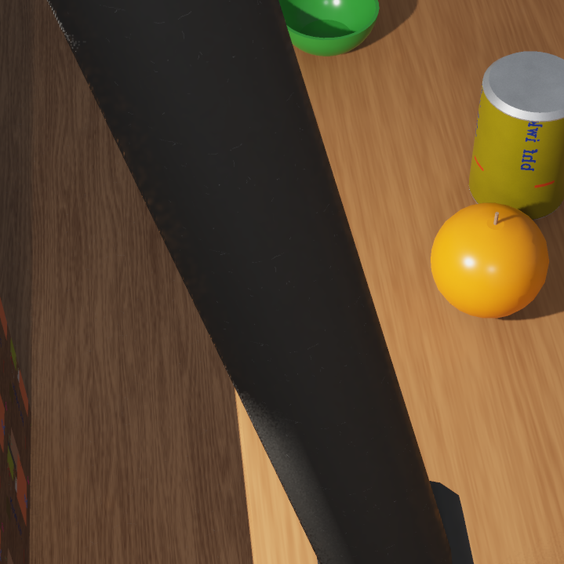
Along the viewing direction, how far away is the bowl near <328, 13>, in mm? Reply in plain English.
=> It's about 1163 millimeters away.
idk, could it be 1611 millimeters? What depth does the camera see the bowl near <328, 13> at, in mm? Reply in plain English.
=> It's 1163 millimeters away.
